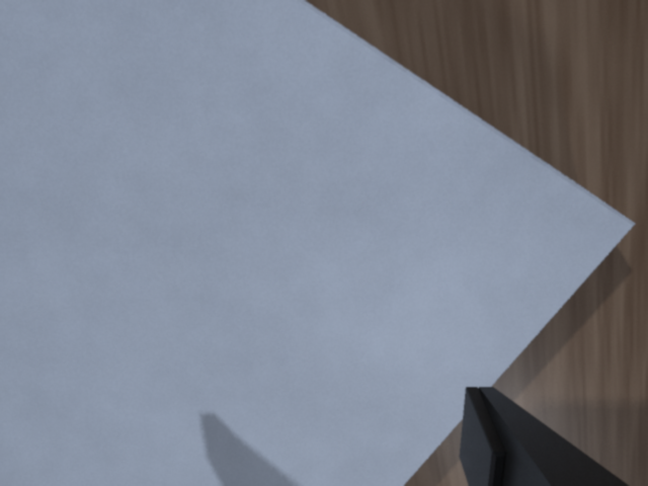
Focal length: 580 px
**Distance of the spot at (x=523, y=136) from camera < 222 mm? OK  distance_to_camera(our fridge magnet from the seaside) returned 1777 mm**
yes

